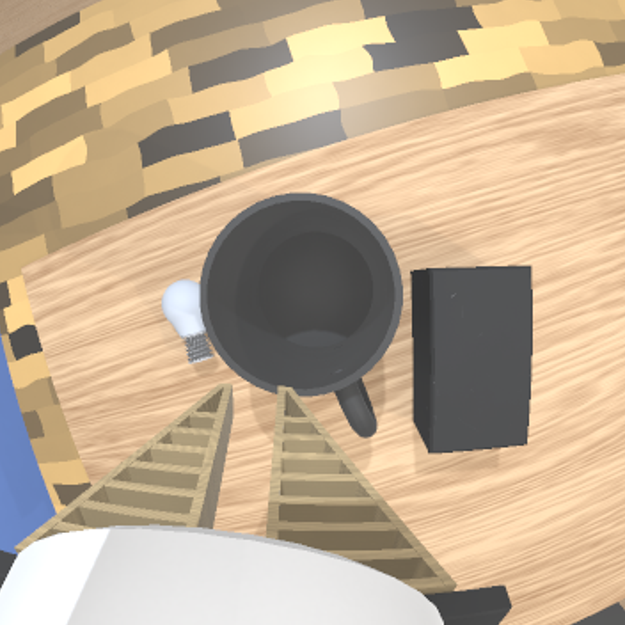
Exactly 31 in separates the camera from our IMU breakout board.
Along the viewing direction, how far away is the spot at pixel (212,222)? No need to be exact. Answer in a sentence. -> The camera sees the spot at pixel (212,222) at a depth of 11 in.
